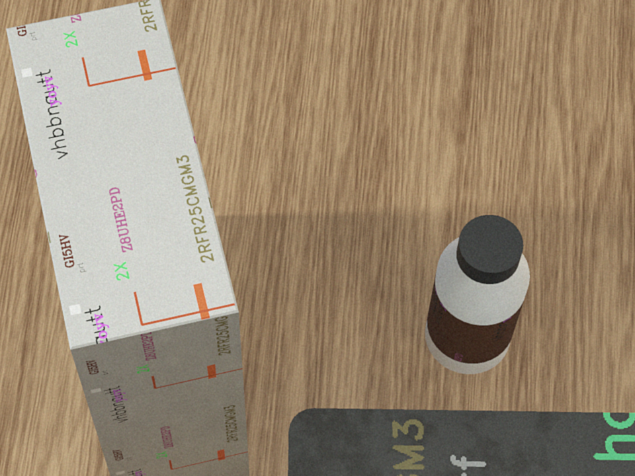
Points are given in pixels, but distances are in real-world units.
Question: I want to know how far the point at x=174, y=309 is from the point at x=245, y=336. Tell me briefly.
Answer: Looks like 22.5 cm.

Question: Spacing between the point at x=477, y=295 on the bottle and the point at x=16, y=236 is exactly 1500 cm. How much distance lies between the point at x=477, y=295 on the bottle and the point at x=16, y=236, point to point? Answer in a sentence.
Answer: That 1500 cm doesn't fit this picture. I'd estimate 26.3 cm.

